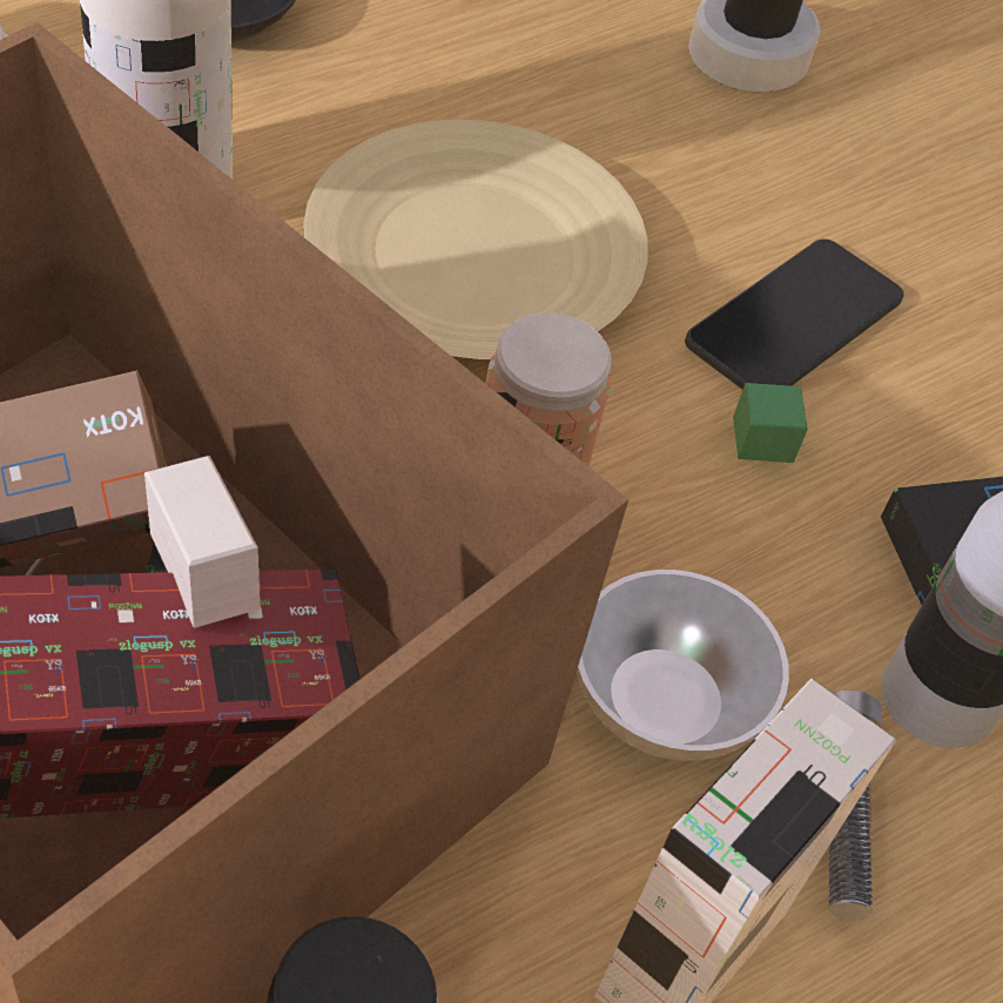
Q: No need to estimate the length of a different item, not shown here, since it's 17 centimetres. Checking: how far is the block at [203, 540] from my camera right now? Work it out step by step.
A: Actual size ~ 7.0 cm
Edges: (169, 466), (238, 614)
Size in pixels = sqrt((238 - 169)**2 + (614 - 466)**2) = 163 px
Focal length ~ 1640 px
Depth = focal length * actual size / size in pixels = 1640 * 7.0 / 163 = 70.4 cm
